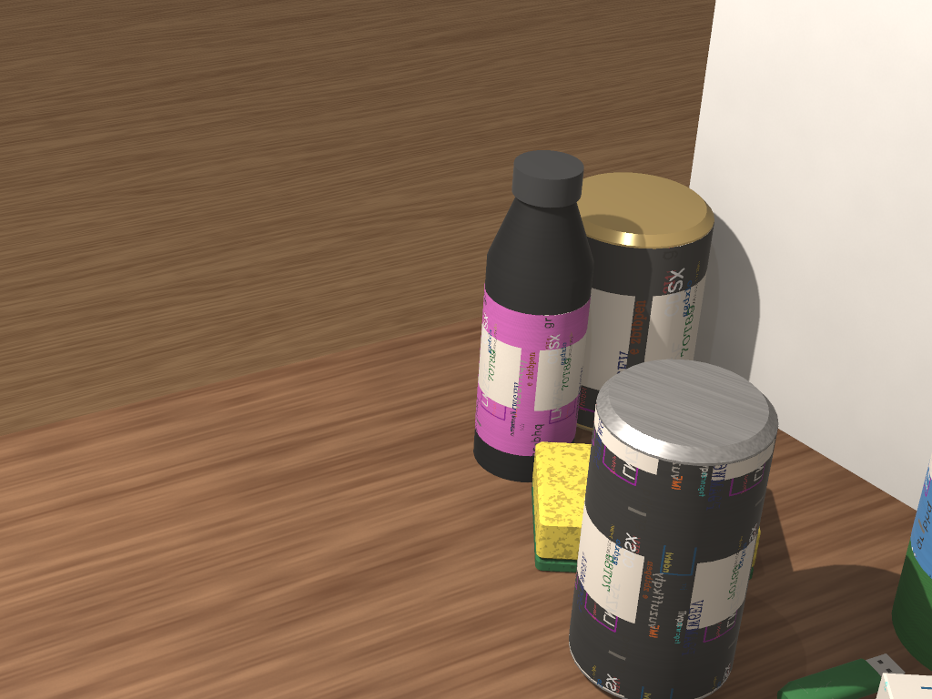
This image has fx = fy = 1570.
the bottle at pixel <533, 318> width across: 0.046 m
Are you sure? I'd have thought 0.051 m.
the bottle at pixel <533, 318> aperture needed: 0.046 m
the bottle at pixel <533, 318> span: 0.155 m
